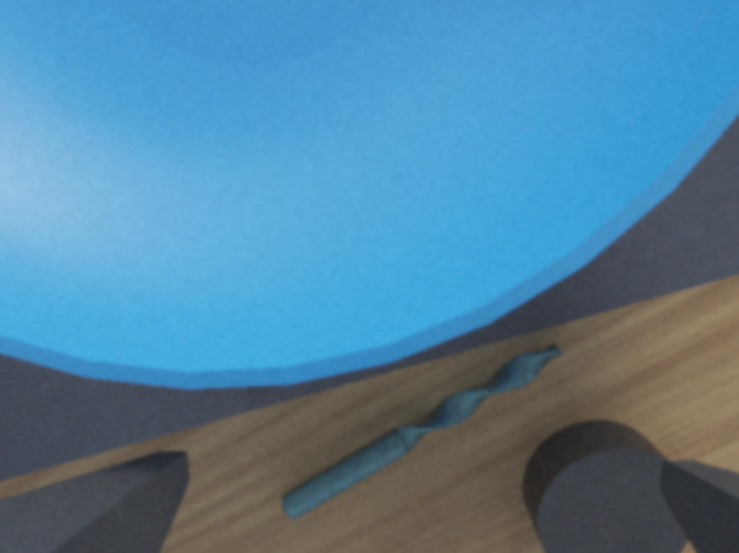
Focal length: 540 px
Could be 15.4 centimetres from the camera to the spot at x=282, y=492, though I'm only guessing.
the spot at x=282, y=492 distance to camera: 14.3 centimetres
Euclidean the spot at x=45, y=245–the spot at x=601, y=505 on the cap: 13.2 centimetres
